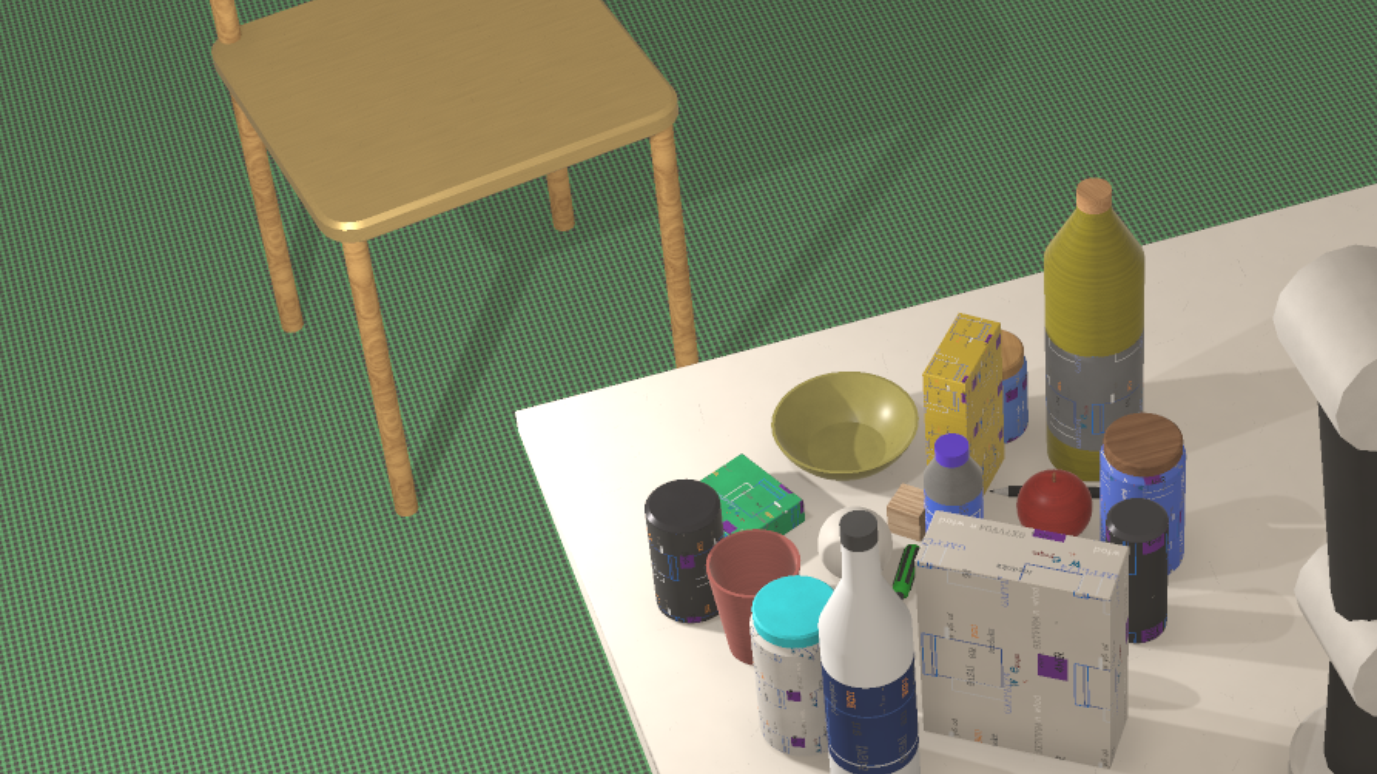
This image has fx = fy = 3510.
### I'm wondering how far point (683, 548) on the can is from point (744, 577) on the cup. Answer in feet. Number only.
0.2

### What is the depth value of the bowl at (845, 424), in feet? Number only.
10.7

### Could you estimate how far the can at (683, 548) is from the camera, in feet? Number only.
9.9

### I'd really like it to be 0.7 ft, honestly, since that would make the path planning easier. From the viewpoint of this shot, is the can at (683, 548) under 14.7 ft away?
Yep

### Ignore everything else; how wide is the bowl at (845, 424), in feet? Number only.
0.4

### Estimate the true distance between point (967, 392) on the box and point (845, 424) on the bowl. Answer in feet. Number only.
0.7

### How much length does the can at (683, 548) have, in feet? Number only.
0.4

